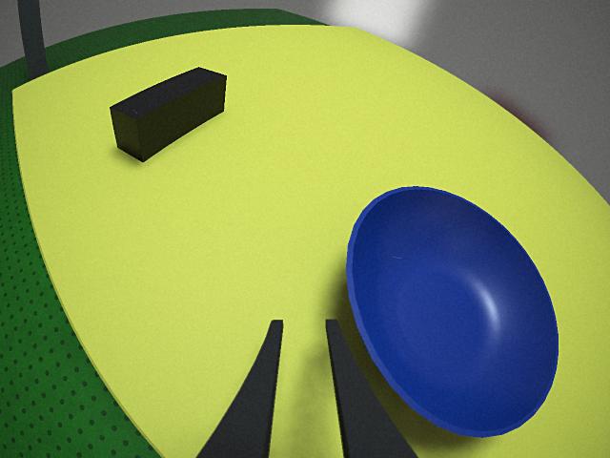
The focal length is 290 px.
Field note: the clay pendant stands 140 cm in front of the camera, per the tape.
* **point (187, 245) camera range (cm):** 16.2
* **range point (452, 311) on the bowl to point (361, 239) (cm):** 8.5
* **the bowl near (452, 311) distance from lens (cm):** 16.9
